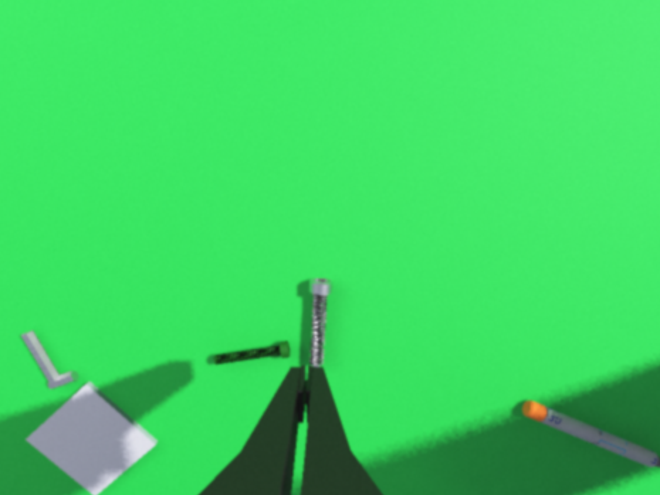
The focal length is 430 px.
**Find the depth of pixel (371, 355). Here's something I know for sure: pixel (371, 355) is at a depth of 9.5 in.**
The distance between the lens and pixel (371, 355) is 9.5 in.

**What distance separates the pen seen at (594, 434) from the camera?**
The range from the camera to the pen seen at (594, 434) is 9.5 in.

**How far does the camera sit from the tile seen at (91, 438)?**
Relative to the camera, the tile seen at (91, 438) sits at a depth of 9.7 in.

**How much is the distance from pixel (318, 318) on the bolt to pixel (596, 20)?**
The Euclidean distance from pixel (318, 318) on the bolt to pixel (596, 20) measures 7.8 in.

